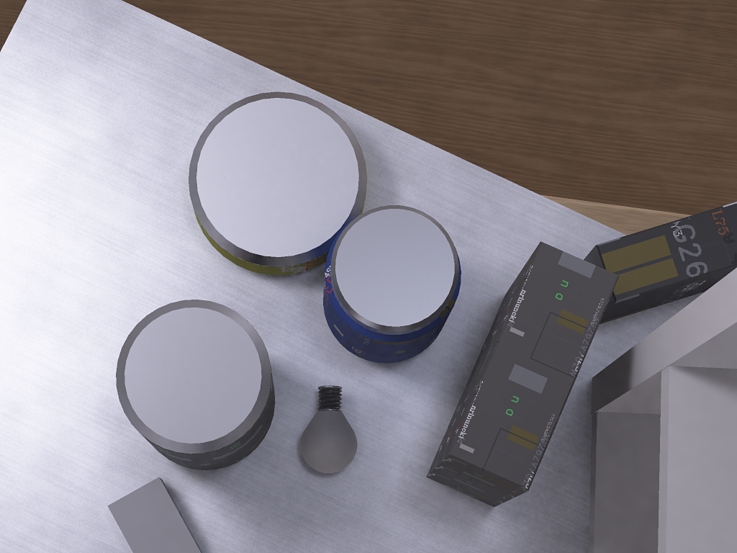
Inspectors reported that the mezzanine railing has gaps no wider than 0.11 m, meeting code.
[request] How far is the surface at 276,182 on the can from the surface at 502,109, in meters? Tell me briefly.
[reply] About 0.818 m.
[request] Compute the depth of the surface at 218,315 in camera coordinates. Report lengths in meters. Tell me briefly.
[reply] 0.871 m or so.
